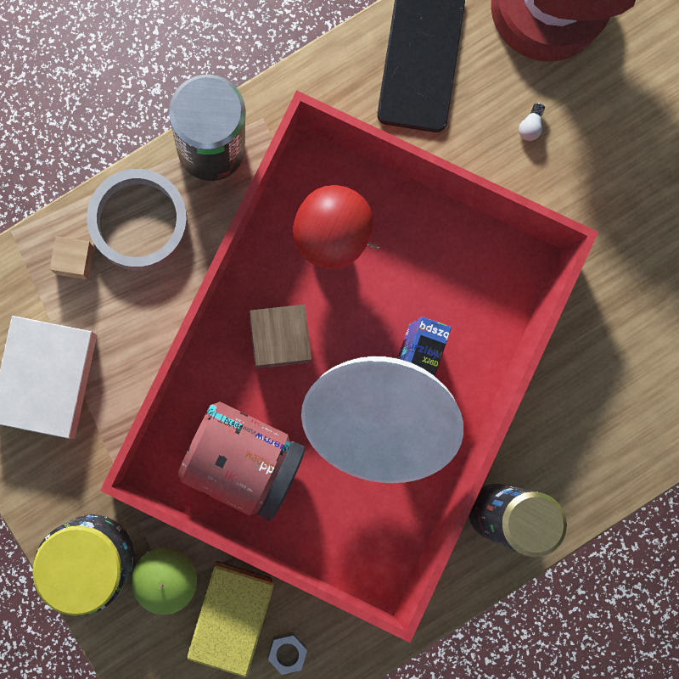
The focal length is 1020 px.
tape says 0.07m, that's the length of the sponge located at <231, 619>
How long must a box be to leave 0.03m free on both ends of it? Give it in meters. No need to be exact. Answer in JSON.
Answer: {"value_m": 0.13}
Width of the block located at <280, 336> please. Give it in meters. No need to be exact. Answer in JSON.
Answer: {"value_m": 0.04}
